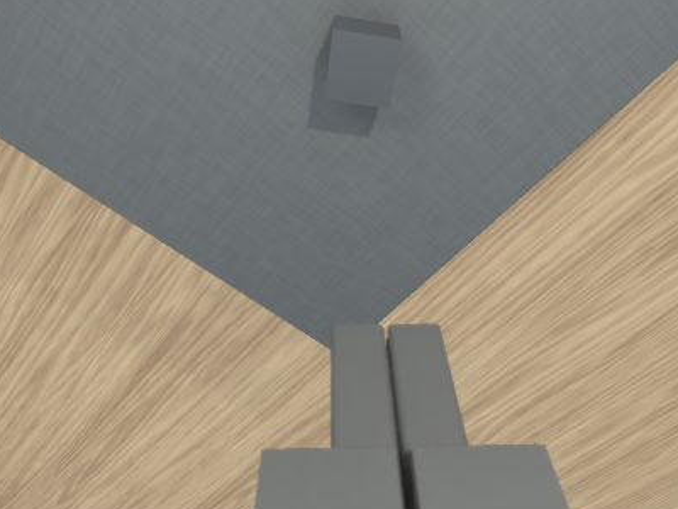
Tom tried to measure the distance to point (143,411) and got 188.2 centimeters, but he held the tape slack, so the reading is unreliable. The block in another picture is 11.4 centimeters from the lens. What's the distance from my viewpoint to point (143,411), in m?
1.62 m, roughly.
